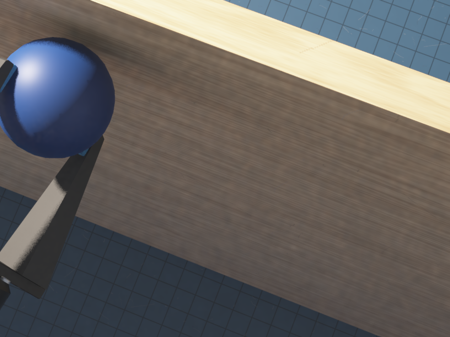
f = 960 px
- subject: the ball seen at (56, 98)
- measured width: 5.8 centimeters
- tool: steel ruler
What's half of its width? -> 2.9 centimeters
